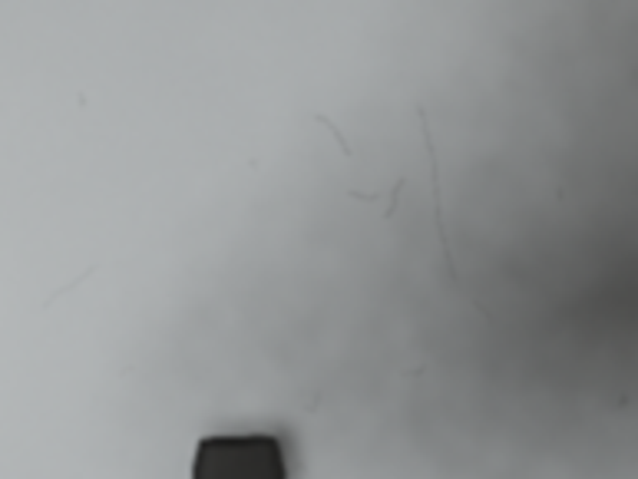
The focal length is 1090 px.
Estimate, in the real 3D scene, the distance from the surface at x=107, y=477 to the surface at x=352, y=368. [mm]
54
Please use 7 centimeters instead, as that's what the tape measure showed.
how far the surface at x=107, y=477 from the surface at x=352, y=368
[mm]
70
